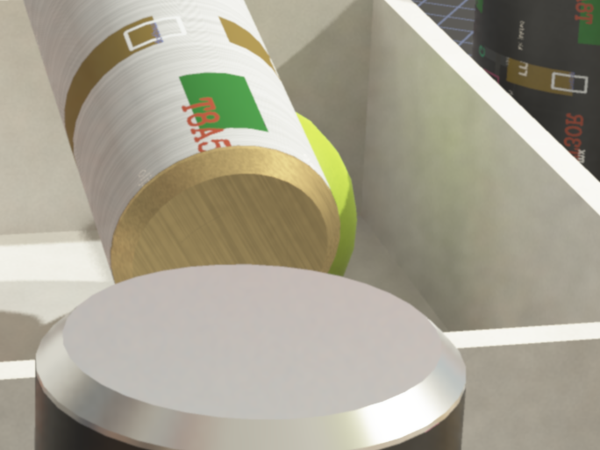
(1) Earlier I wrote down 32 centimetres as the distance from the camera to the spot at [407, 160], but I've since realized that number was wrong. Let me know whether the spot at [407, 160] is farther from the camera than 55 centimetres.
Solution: Yes.
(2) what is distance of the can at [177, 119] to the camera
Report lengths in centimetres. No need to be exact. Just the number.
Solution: 56
